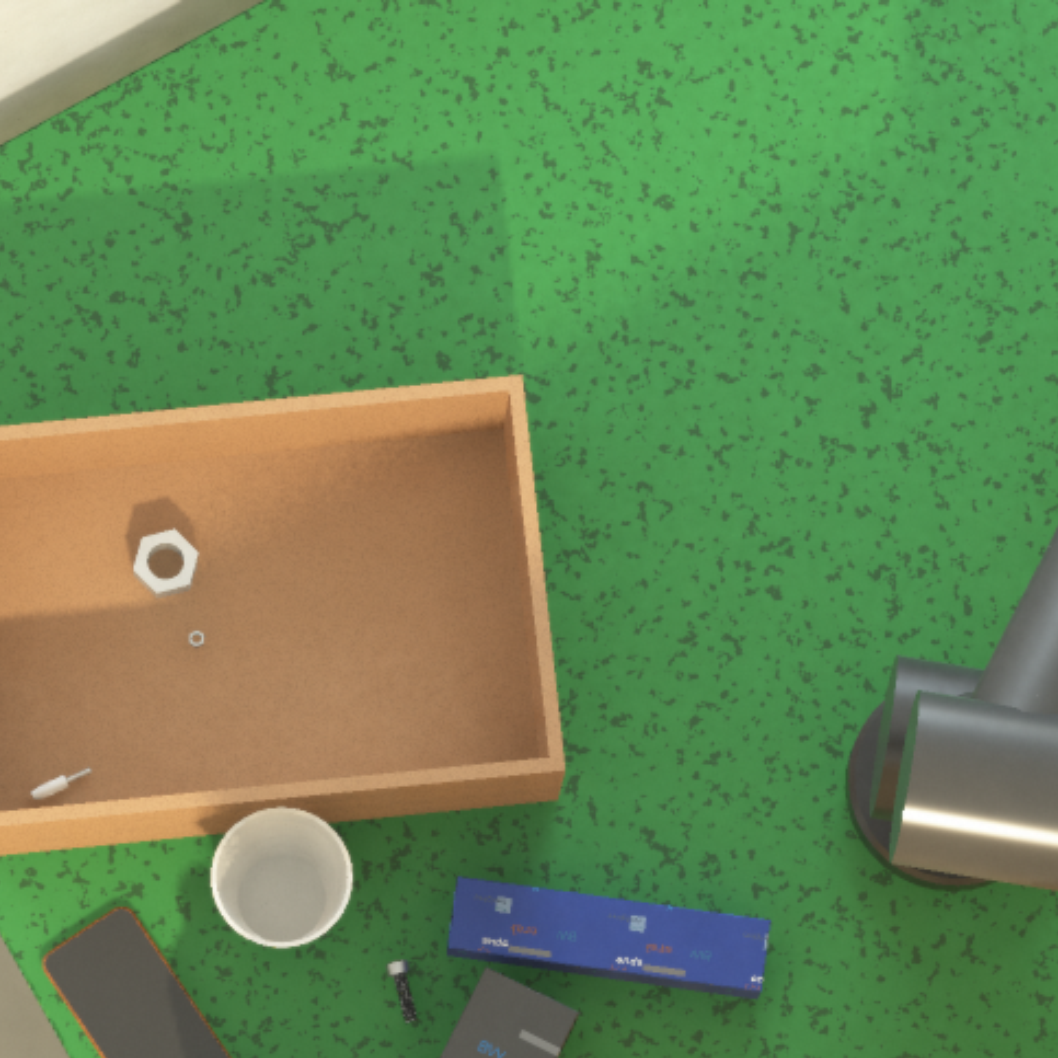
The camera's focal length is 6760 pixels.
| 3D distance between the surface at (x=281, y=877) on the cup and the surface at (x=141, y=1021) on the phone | 0.13 meters |
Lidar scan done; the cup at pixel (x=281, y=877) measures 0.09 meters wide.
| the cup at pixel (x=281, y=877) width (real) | 0.09 meters |
